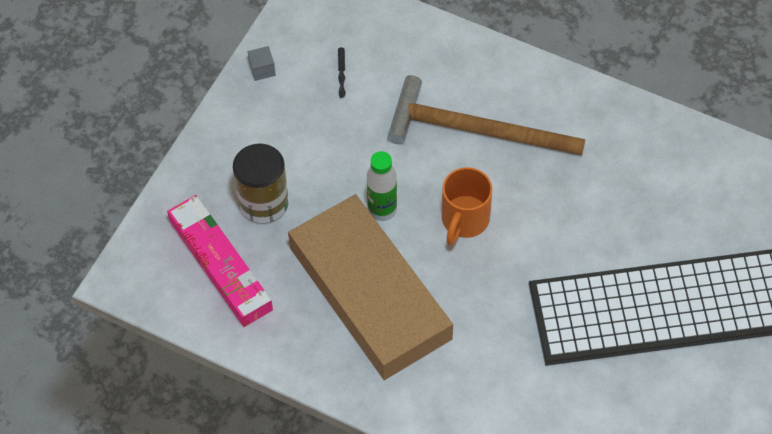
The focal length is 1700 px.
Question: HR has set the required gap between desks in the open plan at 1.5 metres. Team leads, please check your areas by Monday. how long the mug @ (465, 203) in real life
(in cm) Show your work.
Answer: Distance ≈ 246.4 cm
Endpoints: (465, 237), (468, 167)
Size in pixels = √((468 - 465)² + (237 - 167)²) = 70 px
Actual size = distance × size in pixels / focal length = 246.4 × 70 / 1700 = 10.1 cm
